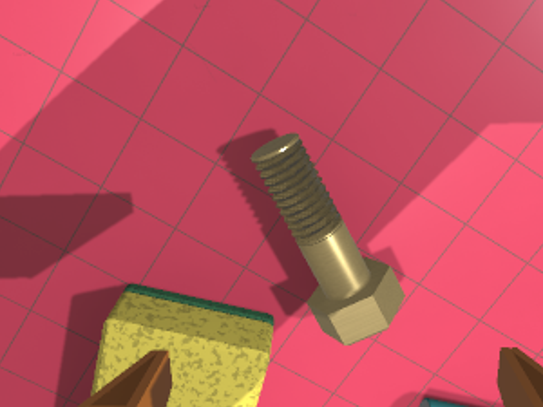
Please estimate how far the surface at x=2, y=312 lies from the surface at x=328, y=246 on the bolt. 14.3cm
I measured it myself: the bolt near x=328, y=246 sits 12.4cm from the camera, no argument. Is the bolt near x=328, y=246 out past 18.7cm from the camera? Nope
